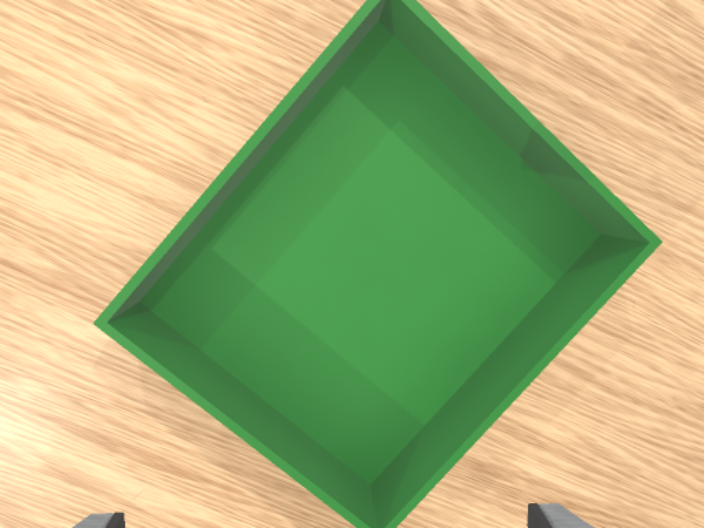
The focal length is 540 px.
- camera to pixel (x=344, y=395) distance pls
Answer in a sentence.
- It's roughly 0.272 metres from the lens.
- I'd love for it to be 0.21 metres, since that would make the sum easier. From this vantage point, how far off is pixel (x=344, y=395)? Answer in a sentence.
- It's roughly 0.272 metres from the lens.
